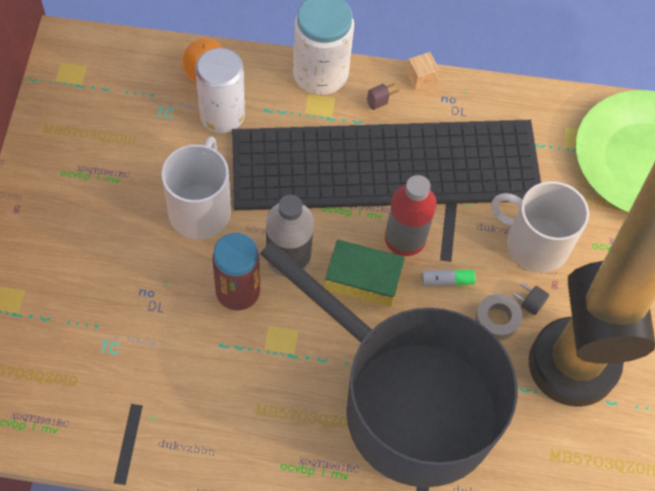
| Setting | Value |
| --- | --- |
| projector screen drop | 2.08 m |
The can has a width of 0.06 m.
